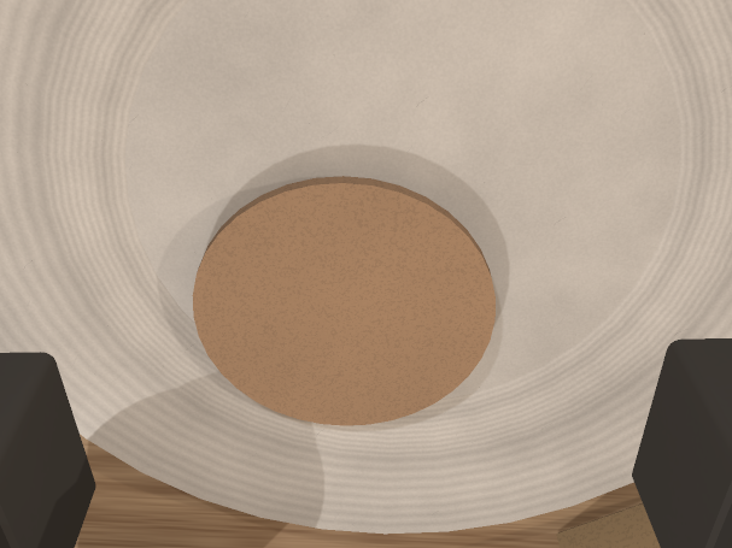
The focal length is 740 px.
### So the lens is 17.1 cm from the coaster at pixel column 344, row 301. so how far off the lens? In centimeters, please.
Based on your figure, 17.1 cm.

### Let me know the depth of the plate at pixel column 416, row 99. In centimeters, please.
Depth: 14.9 cm.

